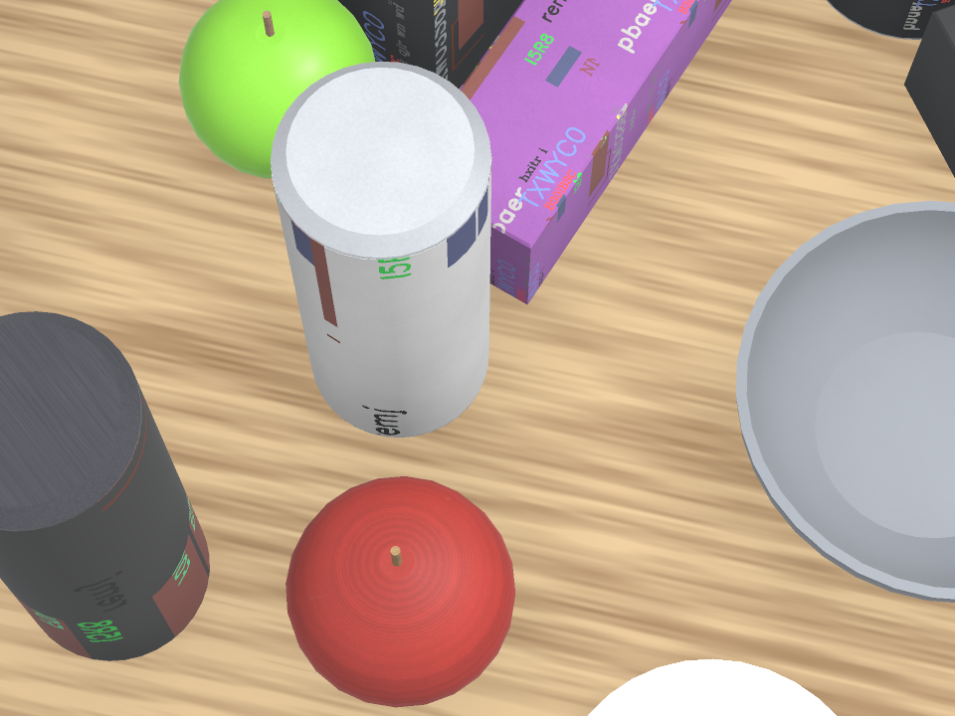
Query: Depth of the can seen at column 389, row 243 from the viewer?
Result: 47cm
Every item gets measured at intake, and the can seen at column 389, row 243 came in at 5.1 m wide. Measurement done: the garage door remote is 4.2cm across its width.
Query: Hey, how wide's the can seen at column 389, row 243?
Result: I think there's been a mix-up: it looks like 5.1cm, not 5.1 m.
